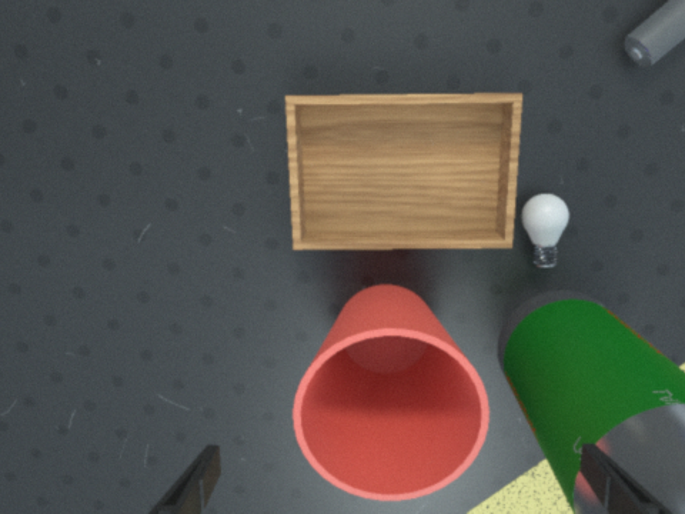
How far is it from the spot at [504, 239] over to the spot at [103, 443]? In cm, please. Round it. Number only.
27
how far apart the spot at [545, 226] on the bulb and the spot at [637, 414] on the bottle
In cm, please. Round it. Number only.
11
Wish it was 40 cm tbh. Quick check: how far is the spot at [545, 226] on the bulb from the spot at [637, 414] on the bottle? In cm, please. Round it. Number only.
11
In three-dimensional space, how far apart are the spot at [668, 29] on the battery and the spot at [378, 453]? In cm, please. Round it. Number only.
24
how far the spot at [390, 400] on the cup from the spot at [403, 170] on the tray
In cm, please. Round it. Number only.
12
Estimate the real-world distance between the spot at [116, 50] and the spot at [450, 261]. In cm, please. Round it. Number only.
20
